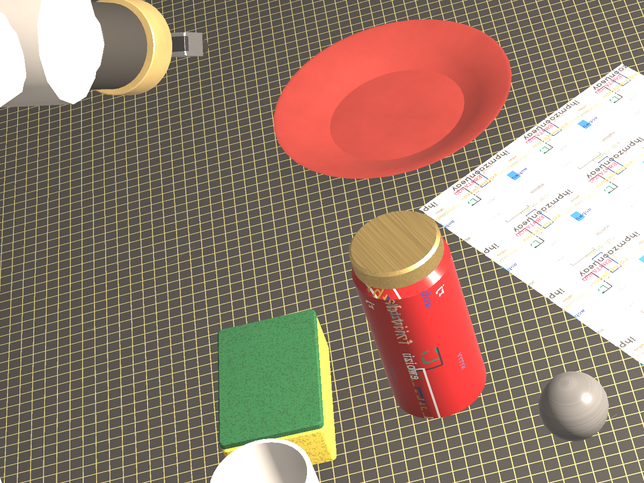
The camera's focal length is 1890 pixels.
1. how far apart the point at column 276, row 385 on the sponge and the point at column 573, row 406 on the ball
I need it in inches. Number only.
8.1
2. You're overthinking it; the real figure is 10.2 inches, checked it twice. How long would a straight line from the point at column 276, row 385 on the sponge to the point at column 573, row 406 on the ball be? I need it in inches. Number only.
10.2
